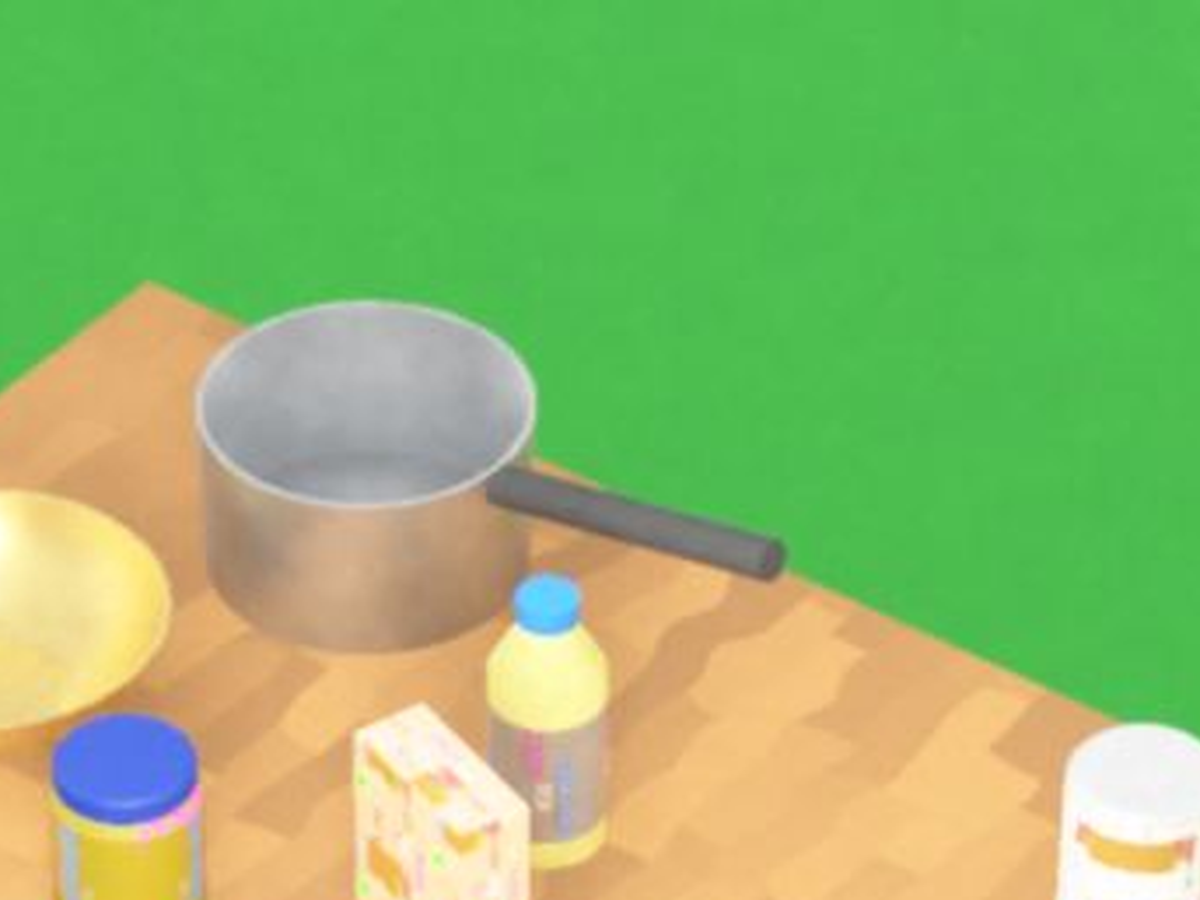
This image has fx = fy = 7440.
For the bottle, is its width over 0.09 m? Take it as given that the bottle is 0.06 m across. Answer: no
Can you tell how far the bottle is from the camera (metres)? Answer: 3.86 m
